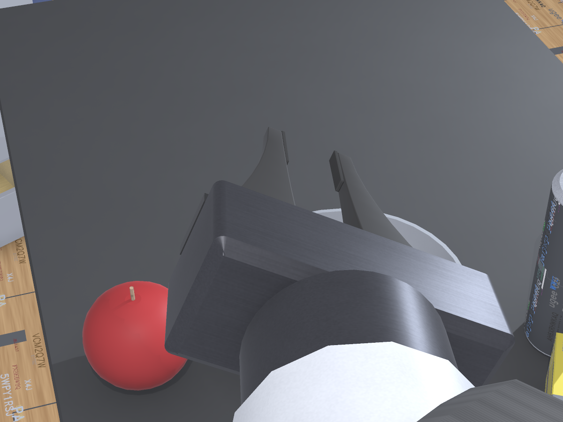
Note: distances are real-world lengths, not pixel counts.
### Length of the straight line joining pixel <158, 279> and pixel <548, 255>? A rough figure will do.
28 cm

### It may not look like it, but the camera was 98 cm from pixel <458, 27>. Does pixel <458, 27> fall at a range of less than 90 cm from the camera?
no

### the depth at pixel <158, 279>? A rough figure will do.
73 cm

